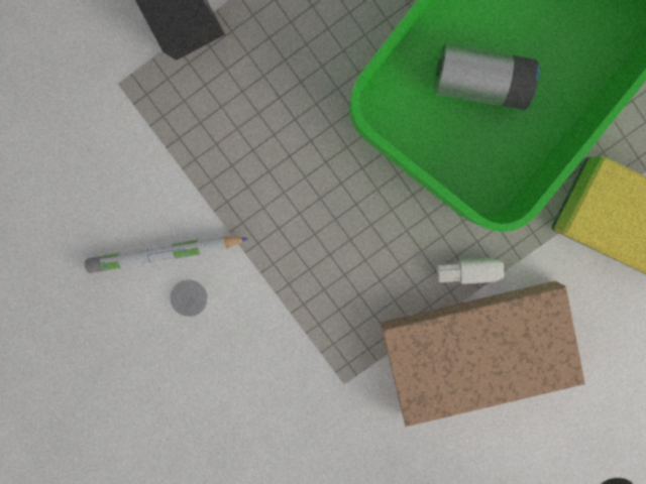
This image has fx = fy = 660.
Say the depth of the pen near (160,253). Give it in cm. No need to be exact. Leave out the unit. 45
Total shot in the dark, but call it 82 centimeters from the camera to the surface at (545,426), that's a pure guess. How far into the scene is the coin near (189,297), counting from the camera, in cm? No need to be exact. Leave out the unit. 46
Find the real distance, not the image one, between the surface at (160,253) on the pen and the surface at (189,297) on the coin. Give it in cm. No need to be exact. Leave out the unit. 4
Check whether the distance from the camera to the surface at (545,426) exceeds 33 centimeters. yes
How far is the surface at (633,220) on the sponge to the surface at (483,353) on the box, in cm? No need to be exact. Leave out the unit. 13
